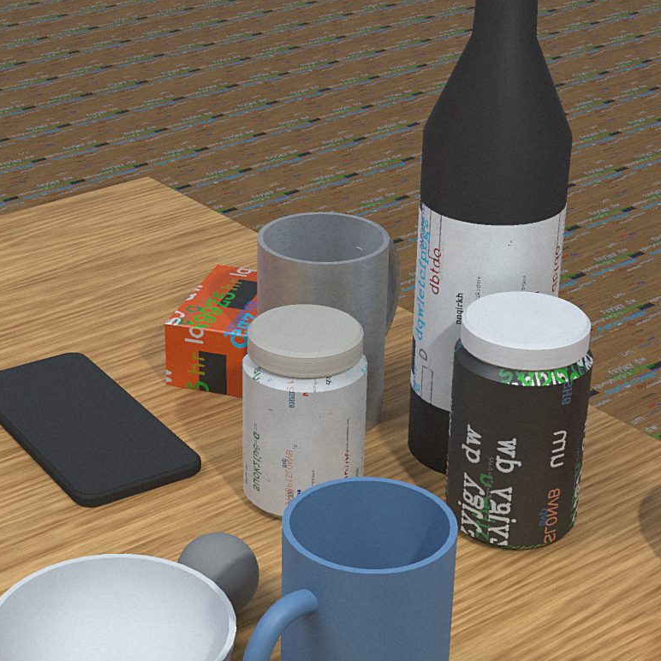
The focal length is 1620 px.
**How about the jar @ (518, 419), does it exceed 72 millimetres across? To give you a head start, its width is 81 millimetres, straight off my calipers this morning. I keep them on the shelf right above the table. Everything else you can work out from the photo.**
Yes.

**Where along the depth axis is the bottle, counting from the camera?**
About 992 millimetres.

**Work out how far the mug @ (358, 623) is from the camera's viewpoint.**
About 783 millimetres.

